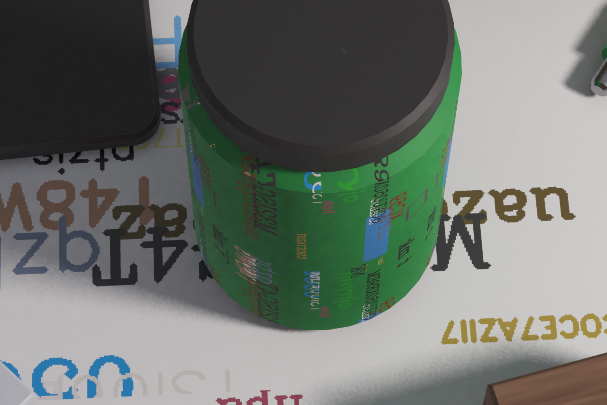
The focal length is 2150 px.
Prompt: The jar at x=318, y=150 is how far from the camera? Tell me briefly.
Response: The jar at x=318, y=150 sits about 589 millimeters away.

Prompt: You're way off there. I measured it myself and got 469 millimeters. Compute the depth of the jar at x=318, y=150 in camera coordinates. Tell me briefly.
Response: It's 469 millimeters, as stated.

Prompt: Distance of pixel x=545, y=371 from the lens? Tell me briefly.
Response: That's 521 millimeters.

